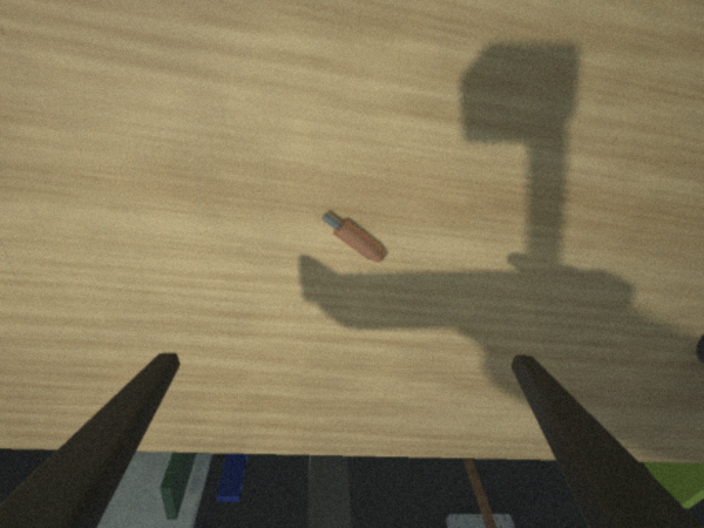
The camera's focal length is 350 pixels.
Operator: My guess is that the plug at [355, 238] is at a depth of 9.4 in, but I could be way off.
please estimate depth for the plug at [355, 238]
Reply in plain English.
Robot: I'd say 7.5 in.
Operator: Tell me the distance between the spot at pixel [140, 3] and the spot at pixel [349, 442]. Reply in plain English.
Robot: Looks like 12.9 in.
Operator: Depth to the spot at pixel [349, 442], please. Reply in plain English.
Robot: The depth is 12.4 in.
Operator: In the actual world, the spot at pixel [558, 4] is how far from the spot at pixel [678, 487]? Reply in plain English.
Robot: My estimate is 106.4 in.
